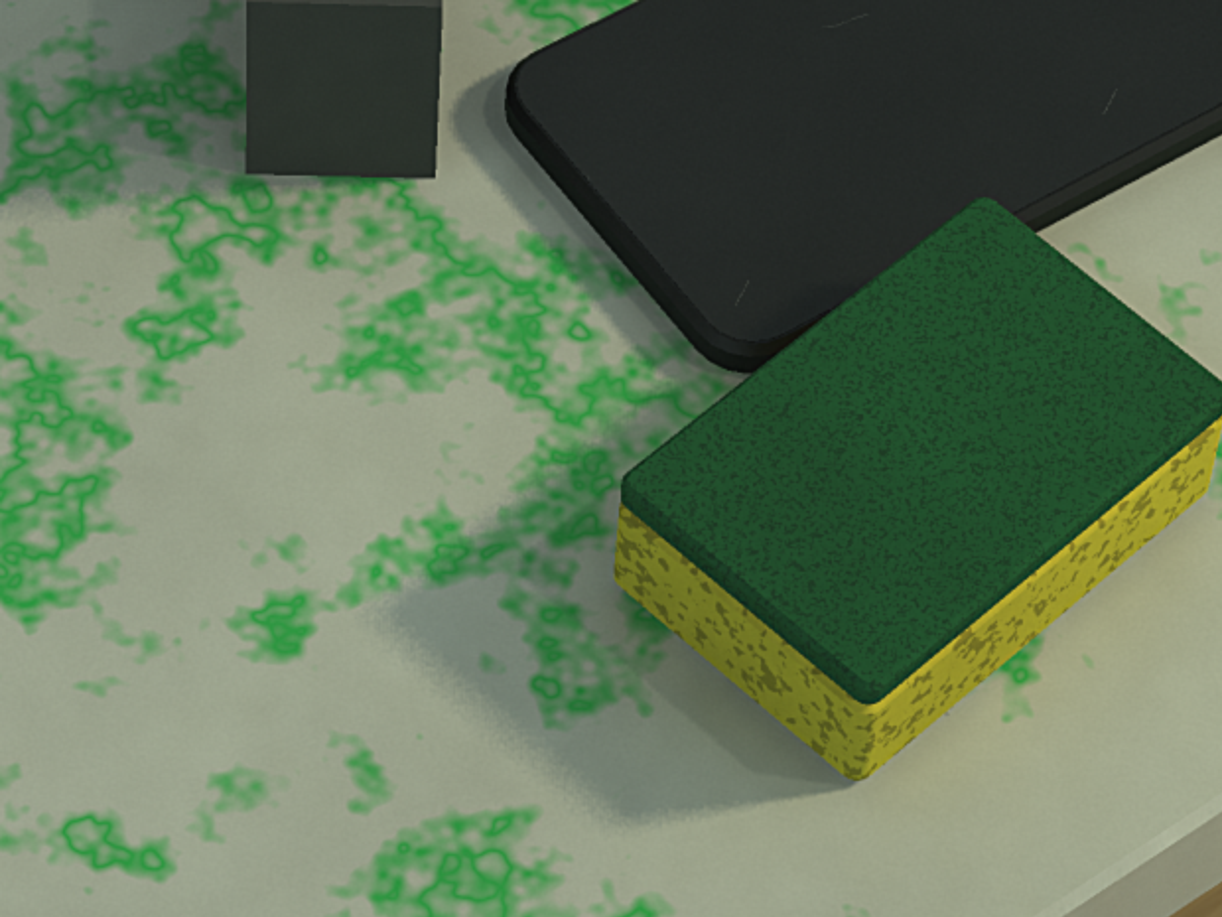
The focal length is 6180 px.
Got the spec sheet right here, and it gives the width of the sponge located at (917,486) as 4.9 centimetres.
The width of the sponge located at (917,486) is 4.9 centimetres.
